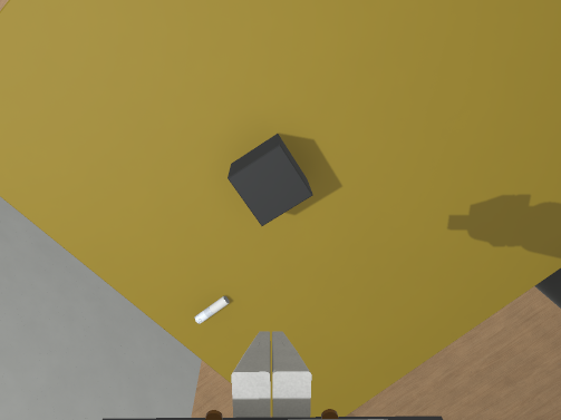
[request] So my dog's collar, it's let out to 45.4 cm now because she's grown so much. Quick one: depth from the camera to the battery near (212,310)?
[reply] The depth is 48.8 cm.
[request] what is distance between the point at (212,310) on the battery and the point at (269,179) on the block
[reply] 18.4 cm or so.
